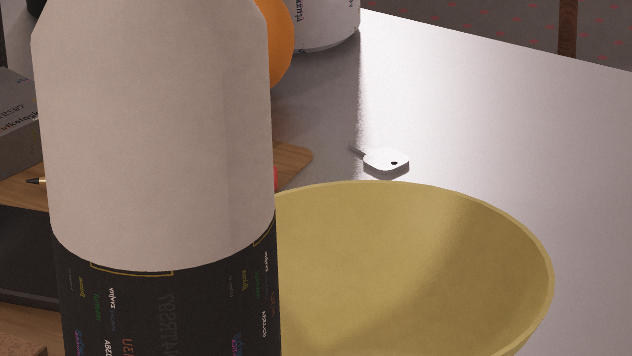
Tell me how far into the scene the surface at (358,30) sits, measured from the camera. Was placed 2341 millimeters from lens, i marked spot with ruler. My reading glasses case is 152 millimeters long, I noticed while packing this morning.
2341 millimeters

